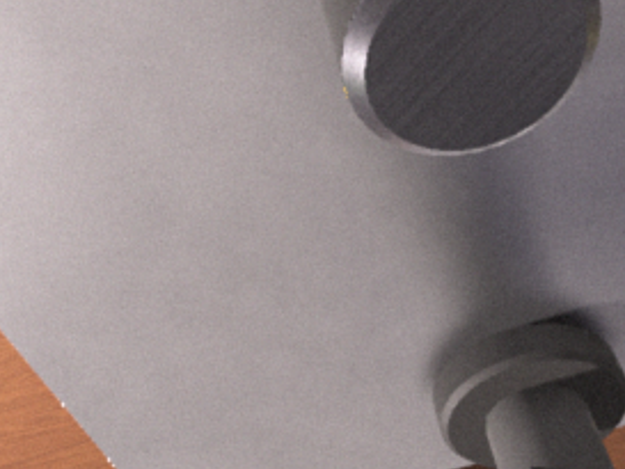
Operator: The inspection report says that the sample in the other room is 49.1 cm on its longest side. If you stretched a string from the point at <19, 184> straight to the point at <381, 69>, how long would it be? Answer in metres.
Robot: Roughly 0.214 m.
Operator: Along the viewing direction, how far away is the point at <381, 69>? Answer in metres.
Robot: Roughly 0.197 m.
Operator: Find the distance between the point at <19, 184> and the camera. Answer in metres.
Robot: Roughly 0.364 m.
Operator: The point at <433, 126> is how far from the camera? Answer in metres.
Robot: Roughly 0.208 m.
